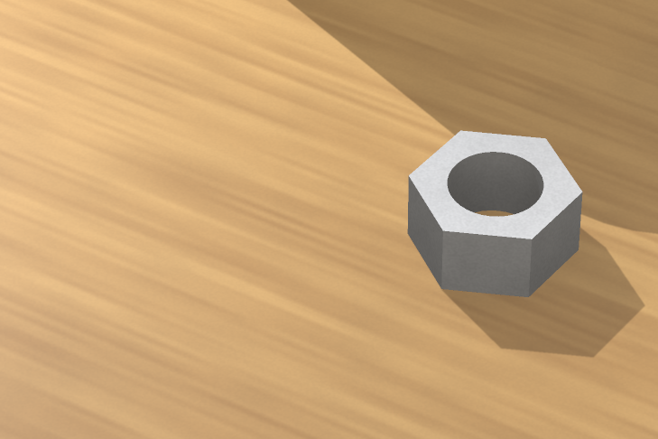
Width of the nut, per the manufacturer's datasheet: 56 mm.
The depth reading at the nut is 933 mm.
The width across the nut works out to 56 mm.
